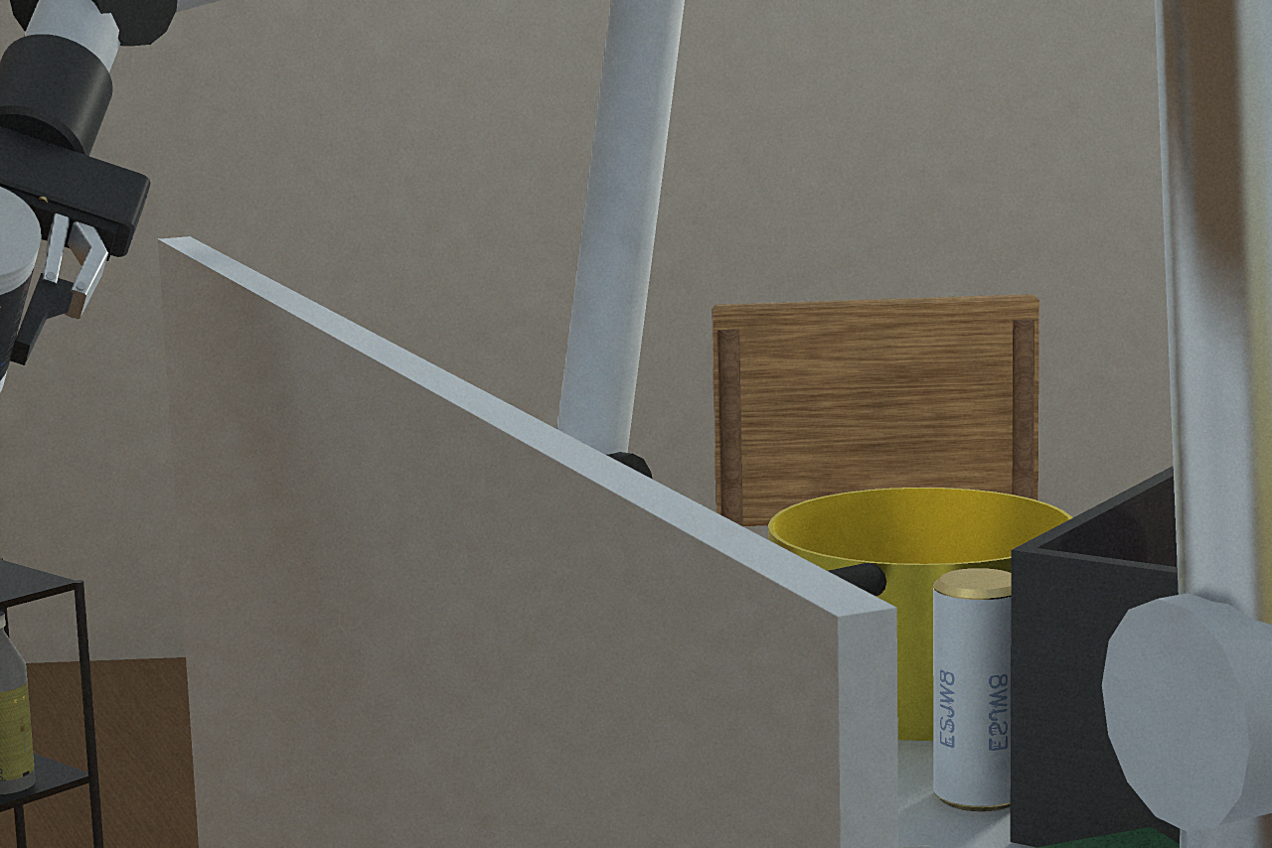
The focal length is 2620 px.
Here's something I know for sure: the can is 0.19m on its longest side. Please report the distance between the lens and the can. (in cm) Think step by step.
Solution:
Physical span = 19.0 cm (from the question)
Edges: (971, 568), (971, 810)
Span in pixels = 810 - 568 = 242 px
Depth = focal length · physical span / span in pixels = 2620 · 19.0 / 242 = 205.7 cm
